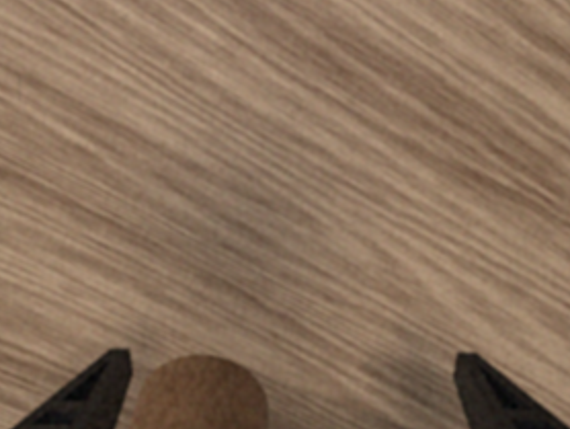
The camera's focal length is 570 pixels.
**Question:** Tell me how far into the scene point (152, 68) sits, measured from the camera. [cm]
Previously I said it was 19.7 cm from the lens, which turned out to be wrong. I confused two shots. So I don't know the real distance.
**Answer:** 14.6 cm.

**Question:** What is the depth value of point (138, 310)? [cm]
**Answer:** 17 cm.

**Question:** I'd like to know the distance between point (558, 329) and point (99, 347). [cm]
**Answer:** 14.3 cm.

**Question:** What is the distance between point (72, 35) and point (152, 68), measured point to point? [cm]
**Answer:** 2.1 cm.

